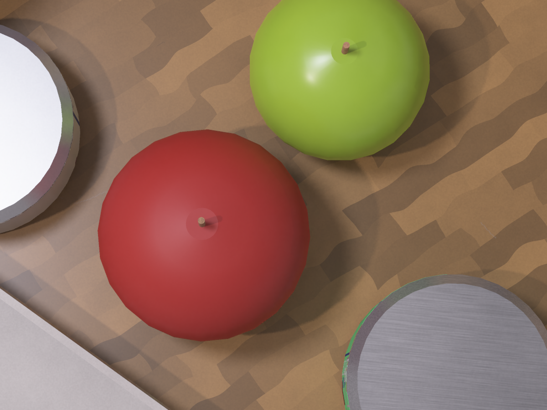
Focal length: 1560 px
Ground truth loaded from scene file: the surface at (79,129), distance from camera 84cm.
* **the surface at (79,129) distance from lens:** 84cm
